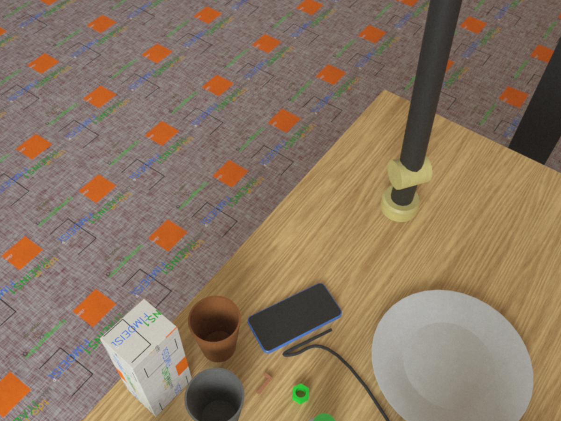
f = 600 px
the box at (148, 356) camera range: 0.791 meters.
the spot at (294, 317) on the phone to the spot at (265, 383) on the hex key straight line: 0.124 meters.
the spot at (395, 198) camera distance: 1.137 meters.
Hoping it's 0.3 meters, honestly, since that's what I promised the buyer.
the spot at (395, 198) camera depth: 1.137 meters.
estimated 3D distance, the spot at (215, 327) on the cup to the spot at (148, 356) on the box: 0.226 meters.
